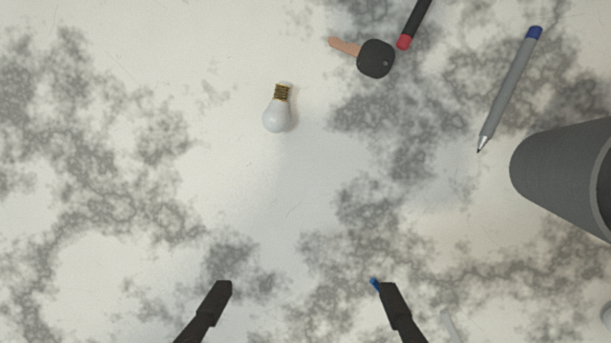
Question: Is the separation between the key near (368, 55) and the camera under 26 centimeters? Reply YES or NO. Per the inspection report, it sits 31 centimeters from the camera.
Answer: NO.

